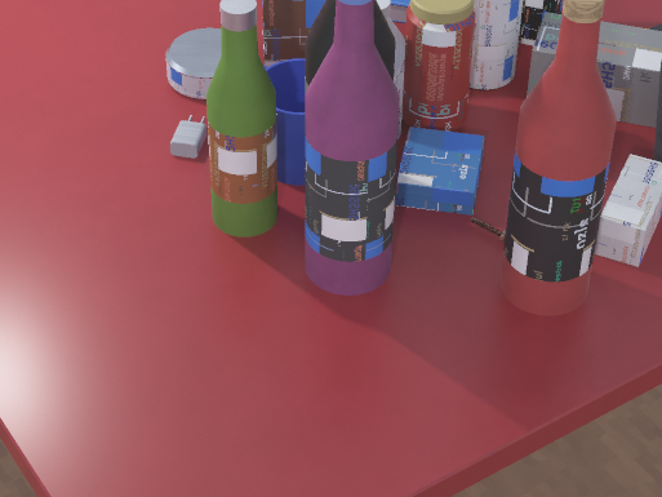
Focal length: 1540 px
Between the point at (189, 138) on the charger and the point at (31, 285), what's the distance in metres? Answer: 0.22 m.
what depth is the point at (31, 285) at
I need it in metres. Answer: 1.34 m.
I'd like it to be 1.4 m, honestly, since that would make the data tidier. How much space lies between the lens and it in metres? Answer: 1.34 m.
